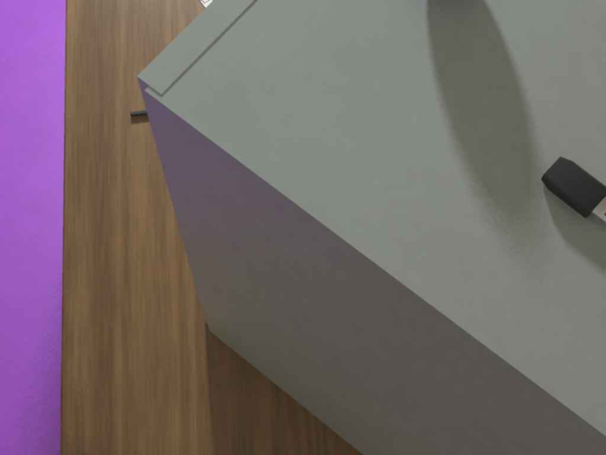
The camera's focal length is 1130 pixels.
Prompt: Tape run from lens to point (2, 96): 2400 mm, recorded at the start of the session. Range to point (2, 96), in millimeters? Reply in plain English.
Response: It's 2400 mm away.

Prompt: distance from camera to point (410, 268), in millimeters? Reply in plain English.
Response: It's 652 mm away.

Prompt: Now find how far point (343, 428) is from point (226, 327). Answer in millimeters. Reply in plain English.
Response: It comes to 145 mm.

